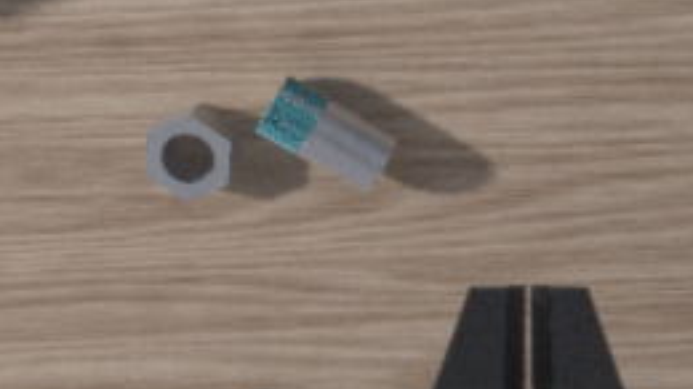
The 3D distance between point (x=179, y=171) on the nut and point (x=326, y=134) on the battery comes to 2.7 inches.
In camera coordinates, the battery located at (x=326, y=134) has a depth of 15.9 inches.
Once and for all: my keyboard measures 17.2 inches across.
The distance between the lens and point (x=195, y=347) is 18.8 inches.
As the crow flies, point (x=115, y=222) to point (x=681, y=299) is 9.7 inches.
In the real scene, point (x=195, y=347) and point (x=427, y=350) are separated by 4 inches, point to point.
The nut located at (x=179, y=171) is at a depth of 17.1 inches.
